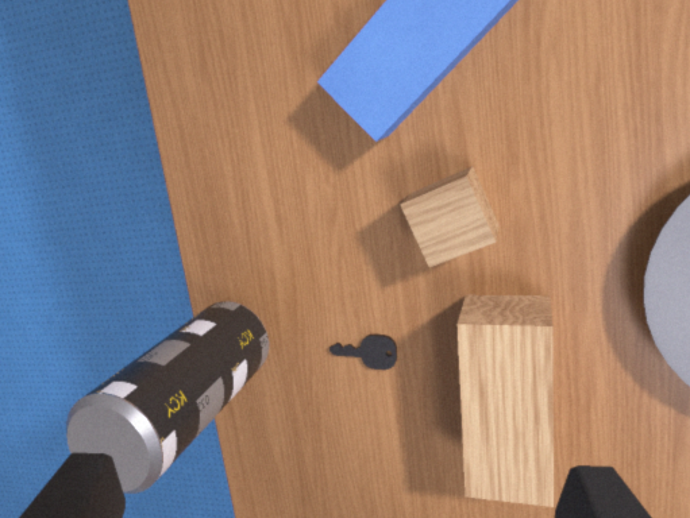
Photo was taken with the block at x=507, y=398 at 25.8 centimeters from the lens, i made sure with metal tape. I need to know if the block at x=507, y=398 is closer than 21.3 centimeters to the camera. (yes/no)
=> No
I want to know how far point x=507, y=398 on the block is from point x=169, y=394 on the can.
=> About 13.8 centimeters
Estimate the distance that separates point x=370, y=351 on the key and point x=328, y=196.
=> About 8 centimeters
